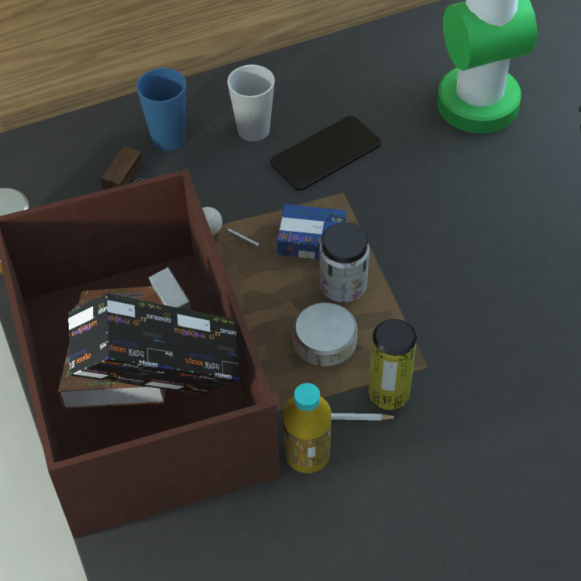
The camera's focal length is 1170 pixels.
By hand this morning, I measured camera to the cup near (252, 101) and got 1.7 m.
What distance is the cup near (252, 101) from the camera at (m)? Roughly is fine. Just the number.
1.7
